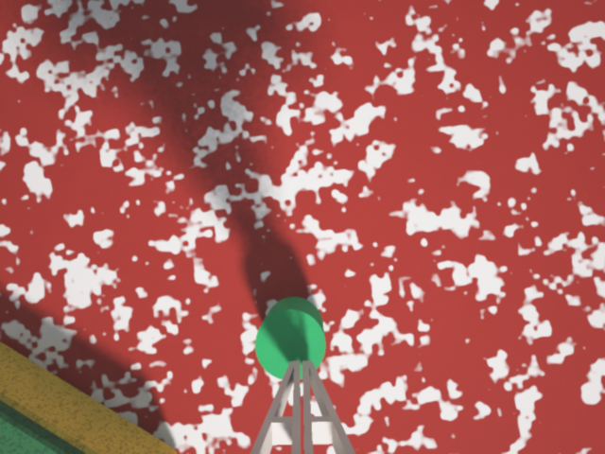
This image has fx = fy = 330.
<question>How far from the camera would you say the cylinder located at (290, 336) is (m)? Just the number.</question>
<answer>0.126</answer>
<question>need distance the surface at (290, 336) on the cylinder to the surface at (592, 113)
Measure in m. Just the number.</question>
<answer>0.167</answer>
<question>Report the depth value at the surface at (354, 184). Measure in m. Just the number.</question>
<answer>0.154</answer>
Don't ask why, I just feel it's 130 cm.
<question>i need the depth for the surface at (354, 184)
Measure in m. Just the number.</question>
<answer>0.154</answer>
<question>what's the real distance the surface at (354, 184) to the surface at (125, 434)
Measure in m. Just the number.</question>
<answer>0.148</answer>
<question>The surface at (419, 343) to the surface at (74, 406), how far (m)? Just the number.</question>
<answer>0.153</answer>
